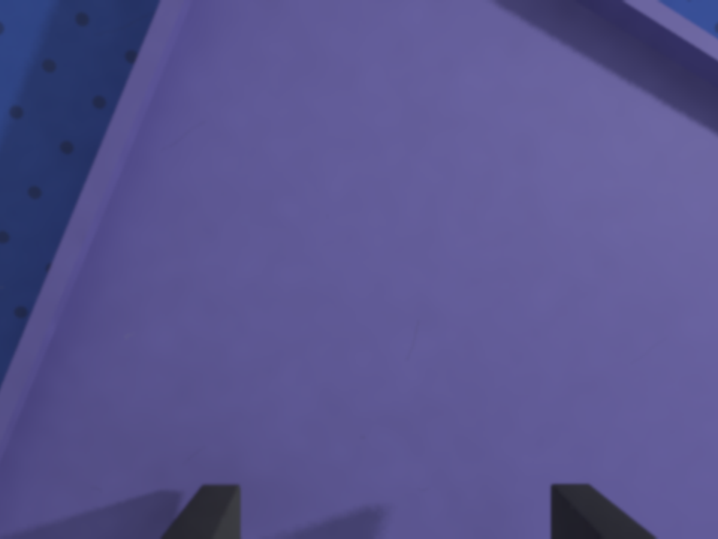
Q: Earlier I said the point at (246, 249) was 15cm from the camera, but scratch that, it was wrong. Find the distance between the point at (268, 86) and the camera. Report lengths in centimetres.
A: 12.3
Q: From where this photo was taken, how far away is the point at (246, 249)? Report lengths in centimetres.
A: 12.7
